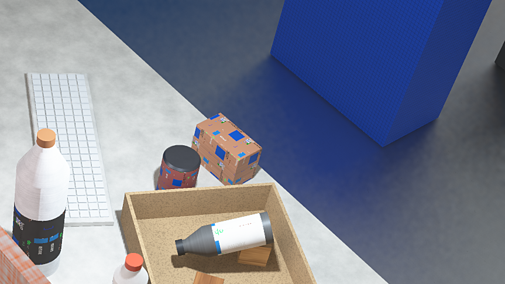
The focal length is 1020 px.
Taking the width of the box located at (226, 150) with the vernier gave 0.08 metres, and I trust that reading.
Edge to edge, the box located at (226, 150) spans 0.08 metres.
